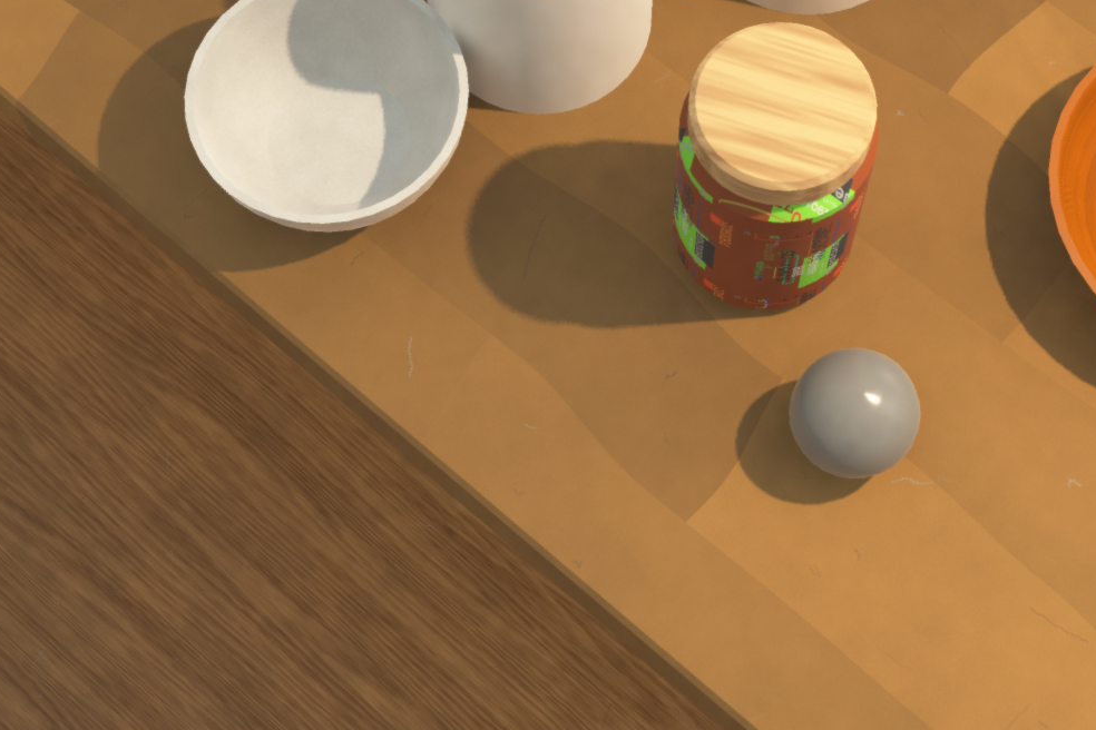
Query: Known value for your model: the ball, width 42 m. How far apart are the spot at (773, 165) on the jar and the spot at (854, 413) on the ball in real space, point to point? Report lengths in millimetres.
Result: roughly 89 millimetres
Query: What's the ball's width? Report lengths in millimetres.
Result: That 42 m doesn't fit this picture. I'd estimate 42 millimetres.
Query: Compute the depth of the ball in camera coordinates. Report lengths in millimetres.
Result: roughly 689 millimetres
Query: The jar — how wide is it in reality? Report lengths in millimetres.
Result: roughly 60 millimetres
